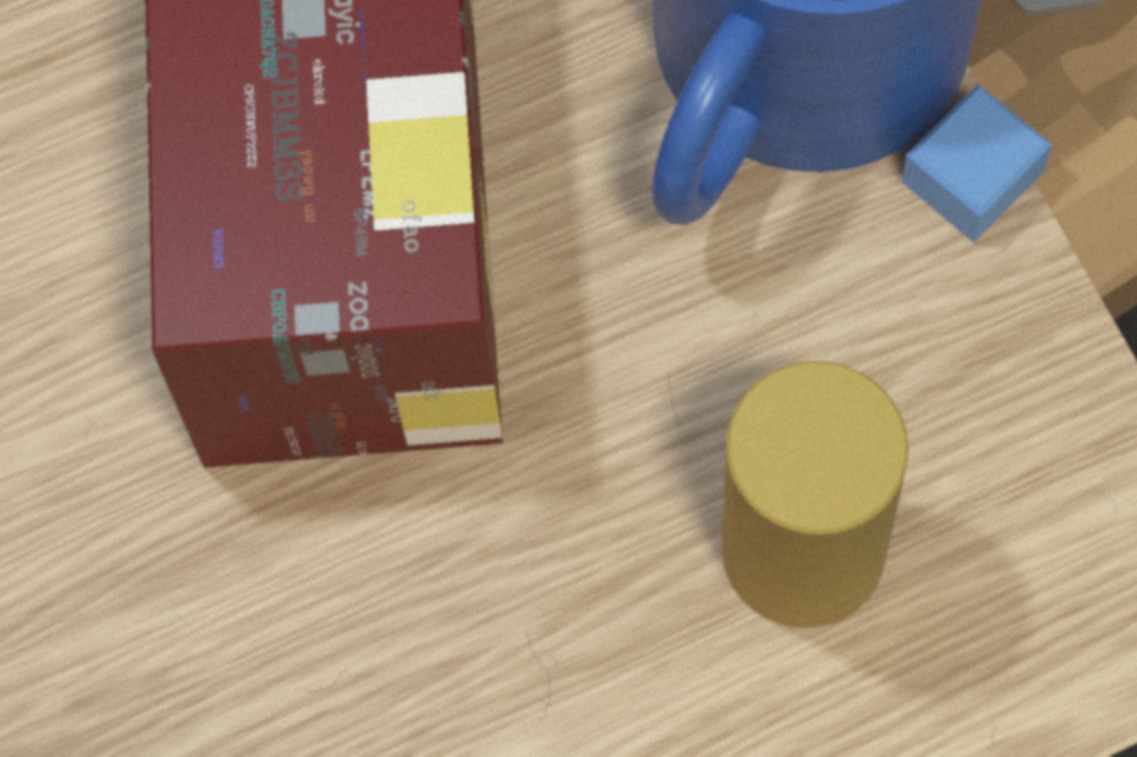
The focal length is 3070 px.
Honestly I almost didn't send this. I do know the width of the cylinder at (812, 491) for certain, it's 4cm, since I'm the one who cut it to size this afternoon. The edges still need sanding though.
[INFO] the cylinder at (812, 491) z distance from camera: 70cm
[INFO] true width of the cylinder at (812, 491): 4cm
